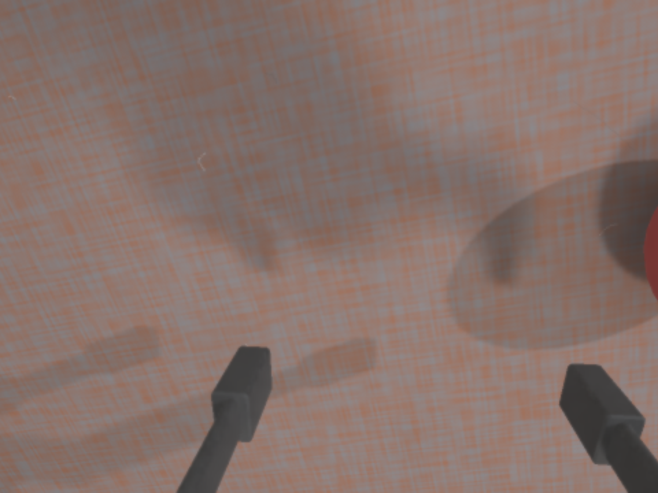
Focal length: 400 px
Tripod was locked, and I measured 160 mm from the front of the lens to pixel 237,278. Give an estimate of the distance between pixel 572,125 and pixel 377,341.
105 mm.

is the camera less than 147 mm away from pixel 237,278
No.

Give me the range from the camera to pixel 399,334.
159 mm.

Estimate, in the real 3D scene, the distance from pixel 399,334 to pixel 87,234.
129 mm.

